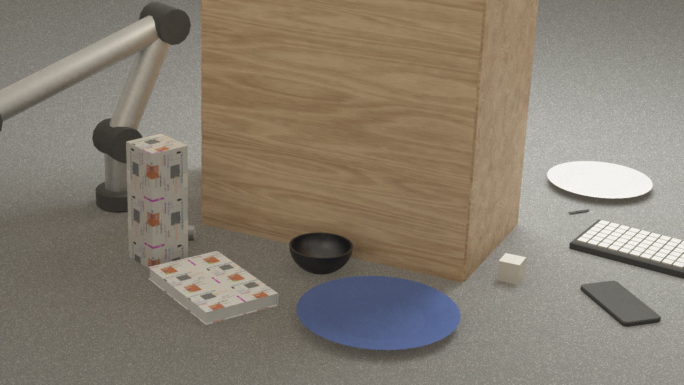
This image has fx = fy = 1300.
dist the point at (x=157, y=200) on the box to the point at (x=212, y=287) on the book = 0.17 meters
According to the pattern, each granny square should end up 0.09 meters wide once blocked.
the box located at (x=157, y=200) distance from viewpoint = 2.07 meters
